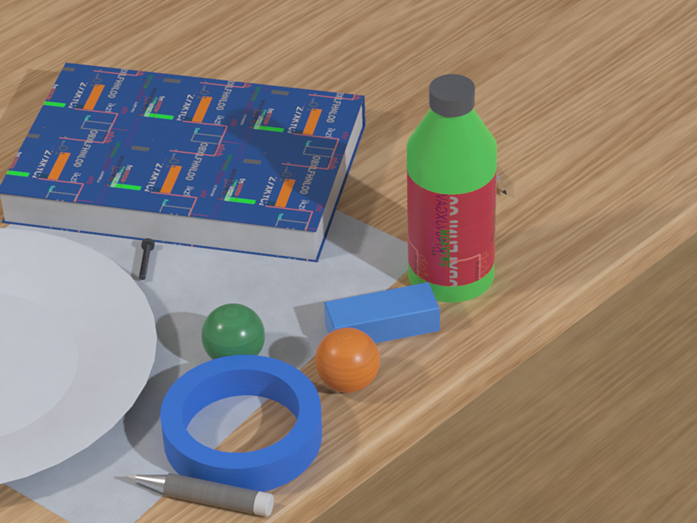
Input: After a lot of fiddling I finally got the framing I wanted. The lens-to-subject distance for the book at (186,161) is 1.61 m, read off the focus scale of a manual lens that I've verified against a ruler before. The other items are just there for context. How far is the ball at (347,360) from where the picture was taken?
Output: 1.44 m
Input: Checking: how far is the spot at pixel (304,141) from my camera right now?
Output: 1.62 m
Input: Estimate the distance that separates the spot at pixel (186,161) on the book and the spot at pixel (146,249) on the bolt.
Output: 0.08 m
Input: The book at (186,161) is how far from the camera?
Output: 1.61 m
